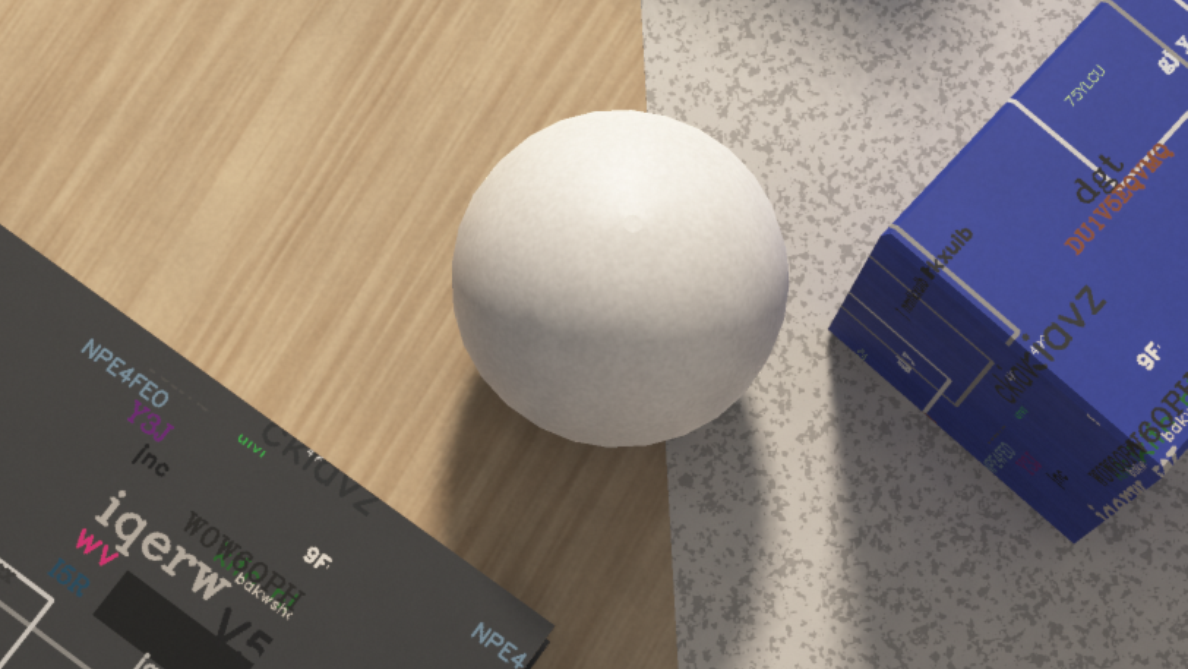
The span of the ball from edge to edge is 0.04 m.
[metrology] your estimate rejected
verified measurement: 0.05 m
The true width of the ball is 0.05 m.
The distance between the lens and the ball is 0.33 m.
